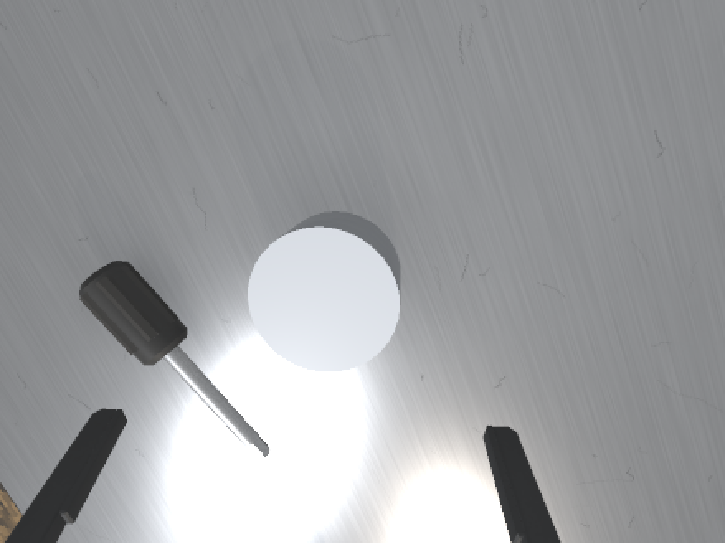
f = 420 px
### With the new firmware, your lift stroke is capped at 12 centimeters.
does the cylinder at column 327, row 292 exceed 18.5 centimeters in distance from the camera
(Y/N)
N

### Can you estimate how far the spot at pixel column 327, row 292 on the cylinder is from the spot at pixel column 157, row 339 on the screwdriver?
8.9 centimeters

